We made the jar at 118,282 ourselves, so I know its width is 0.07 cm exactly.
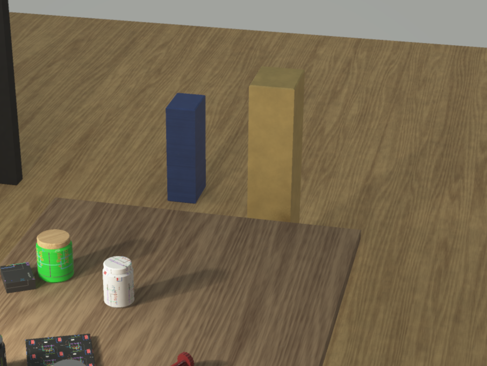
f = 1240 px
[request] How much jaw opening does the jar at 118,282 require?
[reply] Roughly 0.07 meters. The 0.07 cm figure must have the wrong number or unit.
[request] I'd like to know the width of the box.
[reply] I'd put it at 0.07 meters.
